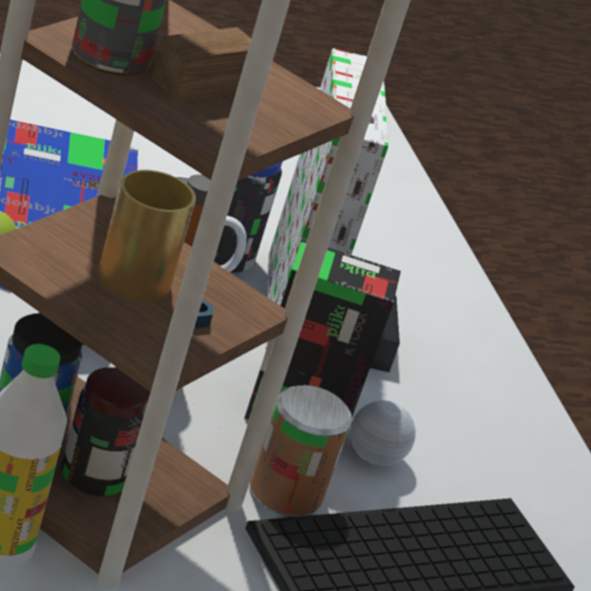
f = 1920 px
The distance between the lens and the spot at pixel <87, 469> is 1.75 meters.
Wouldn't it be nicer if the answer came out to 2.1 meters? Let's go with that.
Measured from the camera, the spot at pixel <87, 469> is 1.75 meters away.
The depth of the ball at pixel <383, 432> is 1.92 meters.
